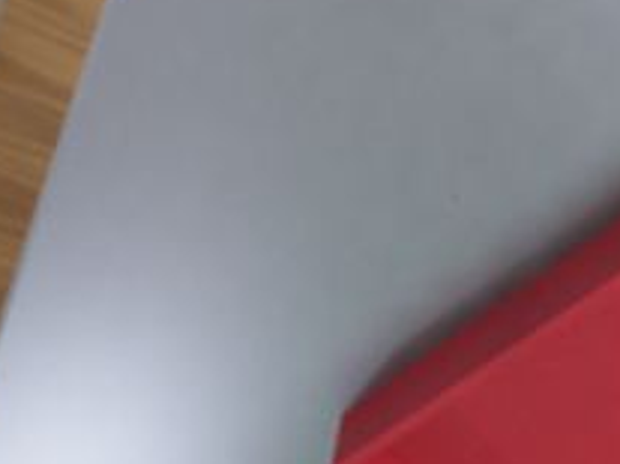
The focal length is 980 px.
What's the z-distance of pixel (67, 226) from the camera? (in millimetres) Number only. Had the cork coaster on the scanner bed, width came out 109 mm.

243

